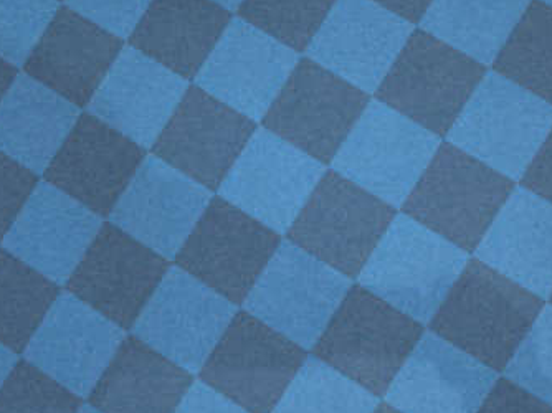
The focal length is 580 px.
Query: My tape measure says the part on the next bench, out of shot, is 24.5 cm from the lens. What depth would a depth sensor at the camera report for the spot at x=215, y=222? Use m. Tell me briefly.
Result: 0.133 m, roughly.
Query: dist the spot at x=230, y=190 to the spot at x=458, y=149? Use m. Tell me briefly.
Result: About 0.052 m.
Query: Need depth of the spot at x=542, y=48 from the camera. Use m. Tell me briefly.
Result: Somewhere near 0.125 m.
